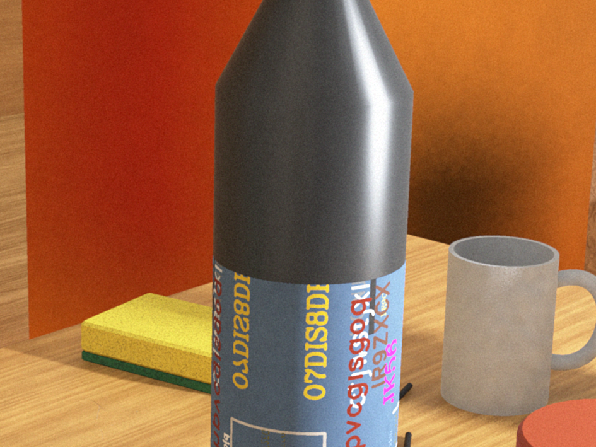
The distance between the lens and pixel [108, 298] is 221 centimeters.
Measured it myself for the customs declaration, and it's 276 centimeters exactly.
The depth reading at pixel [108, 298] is 276 centimeters.
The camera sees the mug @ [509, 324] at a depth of 115 centimeters.
